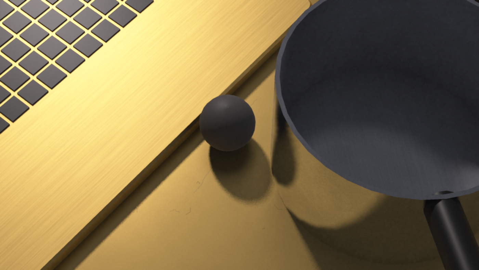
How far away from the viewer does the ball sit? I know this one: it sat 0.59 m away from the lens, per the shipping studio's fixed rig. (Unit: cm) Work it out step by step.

Distance ~ 59.0 cm (as stated)
There's nothing to calculate: the depth is 59.0 cm.
